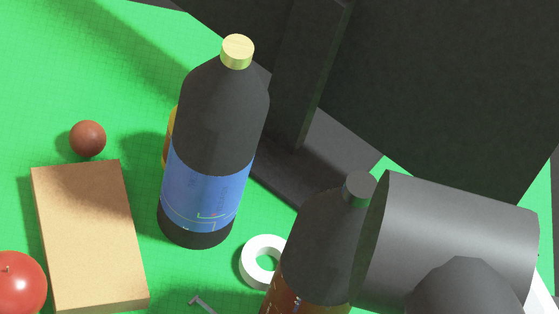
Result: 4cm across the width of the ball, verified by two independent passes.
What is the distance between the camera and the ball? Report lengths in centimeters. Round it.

130cm.

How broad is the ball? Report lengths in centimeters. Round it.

4cm.

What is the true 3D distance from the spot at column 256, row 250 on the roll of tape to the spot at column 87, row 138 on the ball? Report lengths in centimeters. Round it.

22cm.

